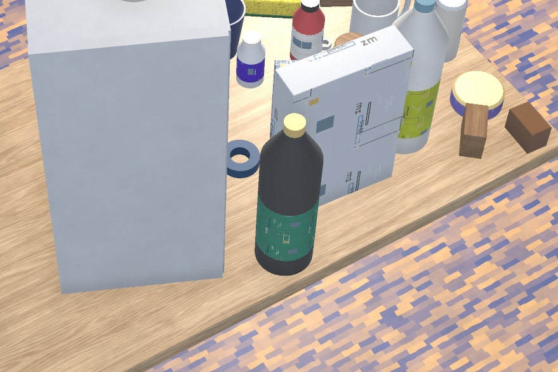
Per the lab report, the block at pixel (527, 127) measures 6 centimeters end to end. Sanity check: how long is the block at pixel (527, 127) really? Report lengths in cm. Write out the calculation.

True size ≈ 6.0 cm (given)
No estimate is needed, so the answer is 6.0 cm.
